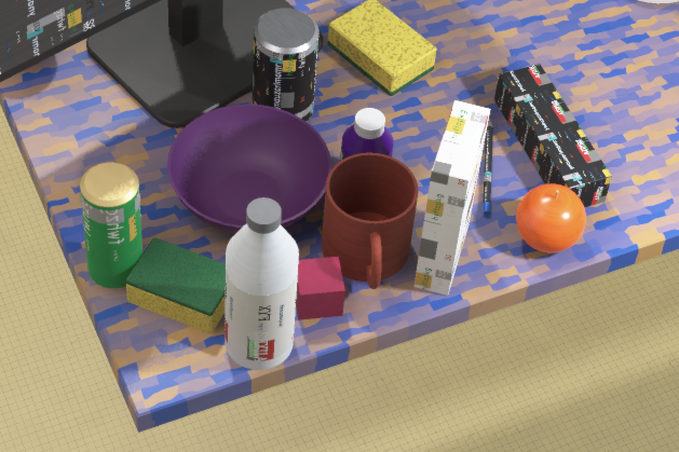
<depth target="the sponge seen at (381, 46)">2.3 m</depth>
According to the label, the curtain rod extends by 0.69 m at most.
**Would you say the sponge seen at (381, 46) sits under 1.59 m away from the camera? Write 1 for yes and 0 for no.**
0

